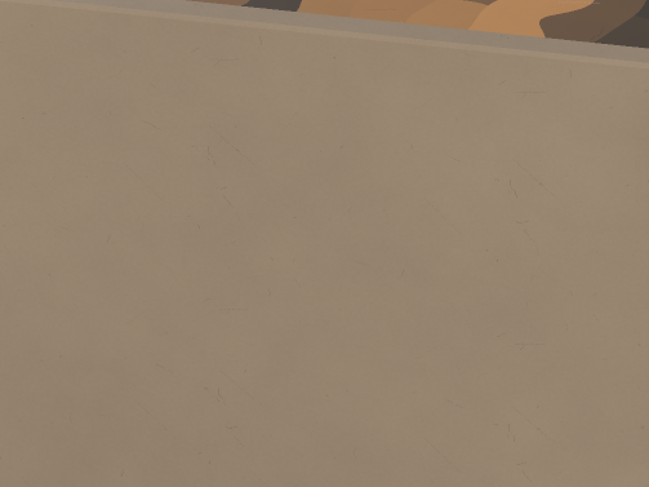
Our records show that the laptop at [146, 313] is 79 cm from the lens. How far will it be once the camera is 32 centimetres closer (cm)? That would be 47 centimetres.
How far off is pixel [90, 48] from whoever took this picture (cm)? The depth is 75.7 centimetres.
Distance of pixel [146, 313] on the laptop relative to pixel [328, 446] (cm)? I get 4.3 centimetres.
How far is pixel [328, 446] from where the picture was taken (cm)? Depth: 79.9 centimetres.
